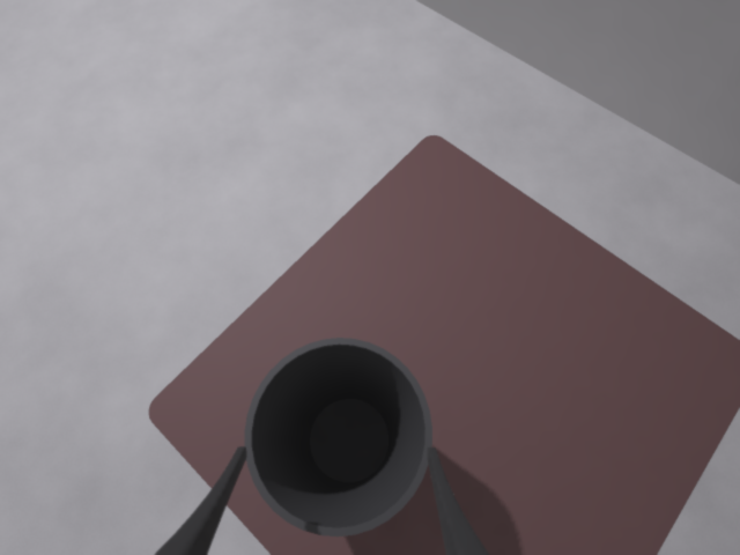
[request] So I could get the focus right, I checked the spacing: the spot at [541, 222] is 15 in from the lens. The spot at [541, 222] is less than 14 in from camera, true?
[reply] no
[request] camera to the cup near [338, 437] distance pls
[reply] about 12.3 in
